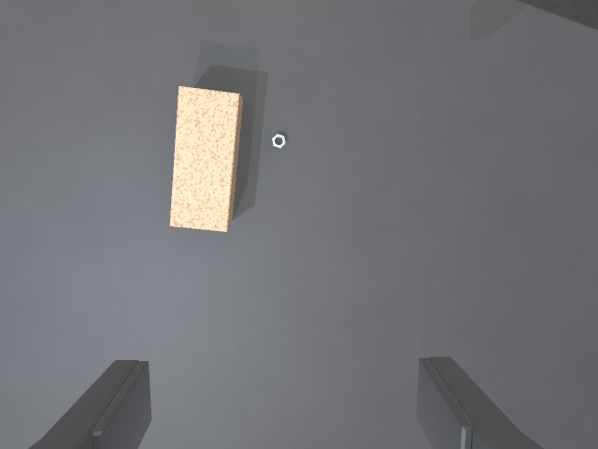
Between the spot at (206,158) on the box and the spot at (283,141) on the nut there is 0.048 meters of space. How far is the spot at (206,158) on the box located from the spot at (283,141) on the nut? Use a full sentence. As the crow flies, the spot at (206,158) on the box to the spot at (283,141) on the nut is 0.048 meters.
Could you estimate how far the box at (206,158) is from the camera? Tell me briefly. The box at (206,158) sits 0.22 meters from the camera.
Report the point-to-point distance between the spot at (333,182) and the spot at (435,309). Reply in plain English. Straight-line distance, the spot at (333,182) to the spot at (435,309): 0.101 meters.
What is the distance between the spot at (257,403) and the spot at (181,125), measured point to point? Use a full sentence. Between the spot at (257,403) and the spot at (181,125), the distance is 0.175 meters.
